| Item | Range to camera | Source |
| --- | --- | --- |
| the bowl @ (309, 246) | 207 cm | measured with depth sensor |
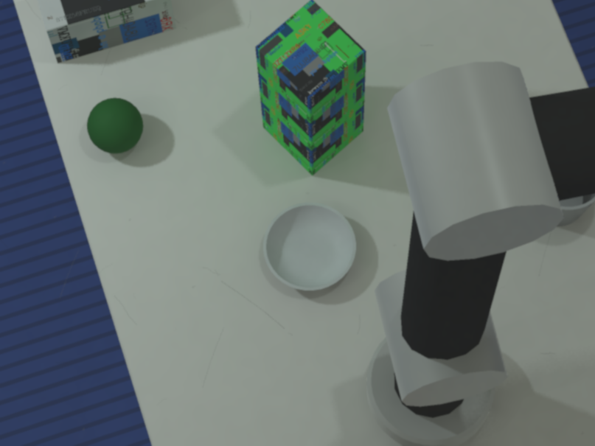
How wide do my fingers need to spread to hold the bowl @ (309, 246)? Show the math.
Distance = 207.0 cm (given)
Edge pixels: (263, 246), (355, 246)
Apparent size = 355 - 263 = 92 px
Focal length ~ 1840 px
True size = distance * apparent size / focal length = 207.0 * 92 / 1840 = 10.3 cm
